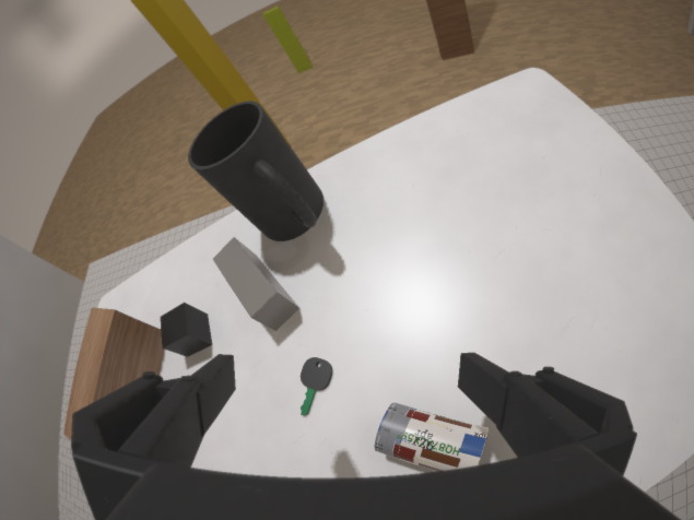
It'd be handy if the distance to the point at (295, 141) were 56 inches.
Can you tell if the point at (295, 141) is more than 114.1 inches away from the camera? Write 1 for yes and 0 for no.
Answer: 0
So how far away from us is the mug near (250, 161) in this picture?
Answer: 8.9 inches, roughly.
